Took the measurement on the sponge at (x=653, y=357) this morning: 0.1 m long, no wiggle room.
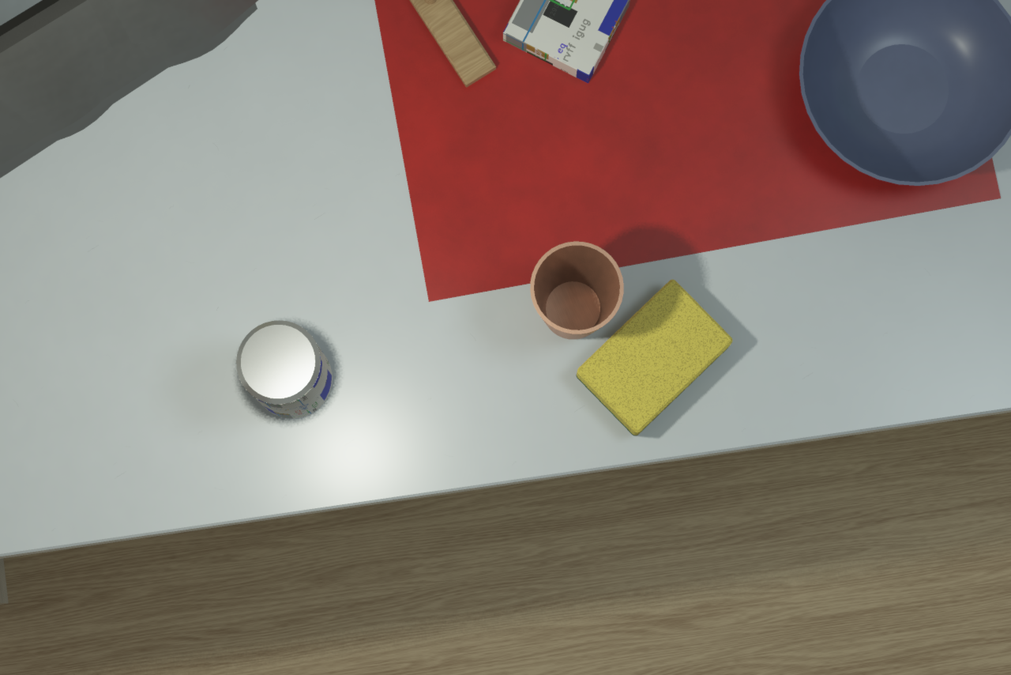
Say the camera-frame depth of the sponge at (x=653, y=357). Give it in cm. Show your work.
Real span = 10.0 cm (given)
Opposite edges: (604, 405), (703, 309)
Span in pixels = sqrt((703 - 604)^2 + (405 - 309)^2) = 138 px
Focal length ≈ 2210 px
Distance = focal length * real span / span in pixels = 2210 * 10.0 / 138 = 160.1 cm
